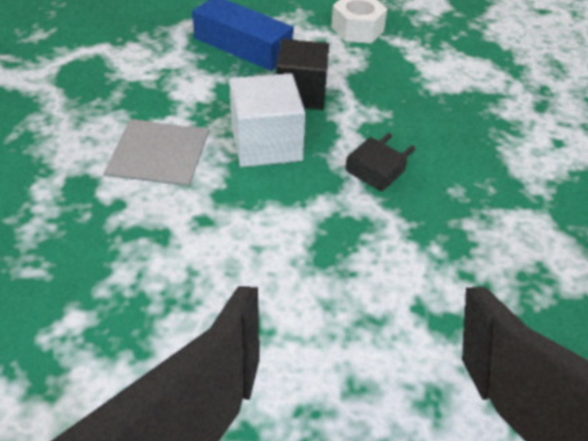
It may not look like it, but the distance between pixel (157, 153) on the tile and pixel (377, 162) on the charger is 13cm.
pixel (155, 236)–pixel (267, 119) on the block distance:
9cm
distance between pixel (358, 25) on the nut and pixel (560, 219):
21cm
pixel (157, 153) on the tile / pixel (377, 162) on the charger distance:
13cm
